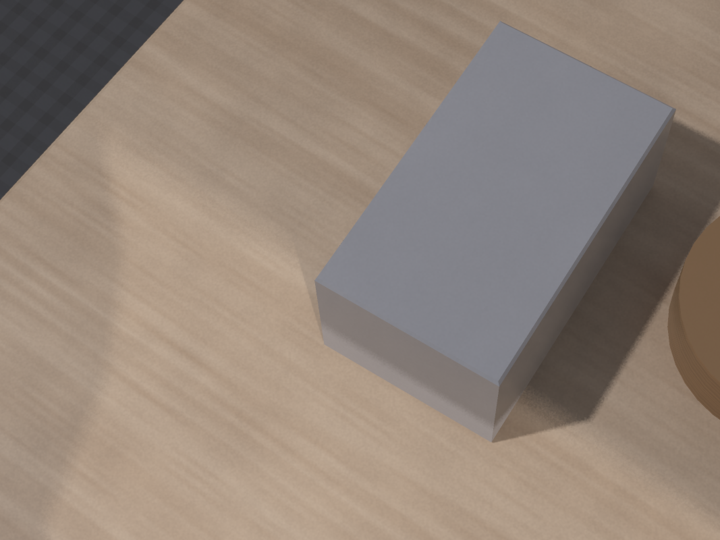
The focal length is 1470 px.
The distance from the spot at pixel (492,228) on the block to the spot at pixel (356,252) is 3.4 centimeters.
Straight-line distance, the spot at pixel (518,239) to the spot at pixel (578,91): 4.5 centimeters.
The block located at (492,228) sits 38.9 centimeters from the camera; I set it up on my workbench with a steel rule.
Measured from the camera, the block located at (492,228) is 38.9 centimeters away.
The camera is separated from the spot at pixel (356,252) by 38.7 centimeters.
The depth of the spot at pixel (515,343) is 37.5 centimeters.
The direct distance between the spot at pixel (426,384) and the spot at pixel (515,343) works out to 3.6 centimeters.
